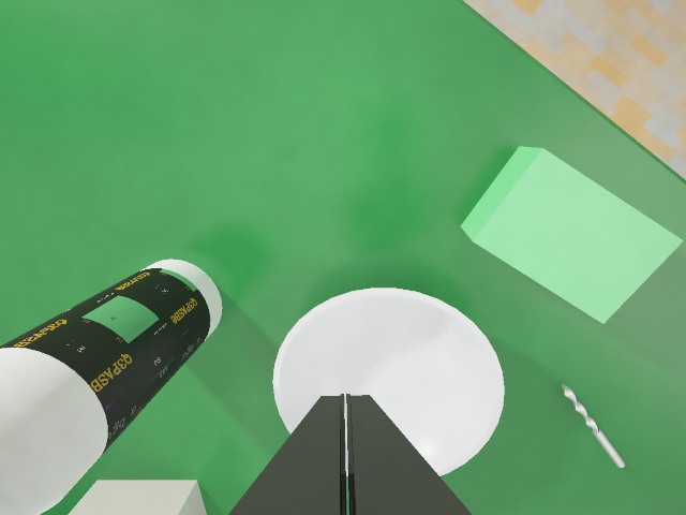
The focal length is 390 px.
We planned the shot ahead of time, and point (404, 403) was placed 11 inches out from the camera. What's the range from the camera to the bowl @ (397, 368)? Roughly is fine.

11 inches.

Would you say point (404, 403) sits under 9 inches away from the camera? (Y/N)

N.

